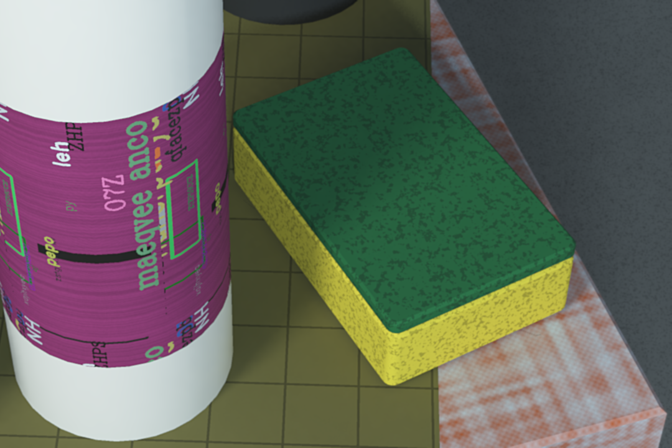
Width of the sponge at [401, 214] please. 3.2 in, roughly.
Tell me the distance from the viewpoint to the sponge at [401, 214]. 25.7 in, roughly.
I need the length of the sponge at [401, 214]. Approximately 4.7 in.
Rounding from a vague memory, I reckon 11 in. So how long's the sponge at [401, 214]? About 4.7 in, I think.
